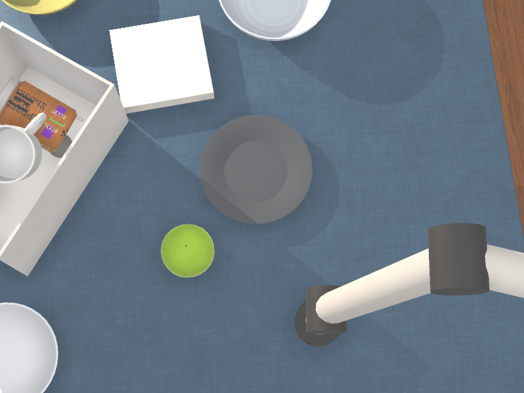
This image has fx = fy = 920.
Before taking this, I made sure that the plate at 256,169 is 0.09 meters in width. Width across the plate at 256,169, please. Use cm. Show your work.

True size ≈ 9.0 cm (your figure)
There's nothing to calculate: the width is 9.0 cm.
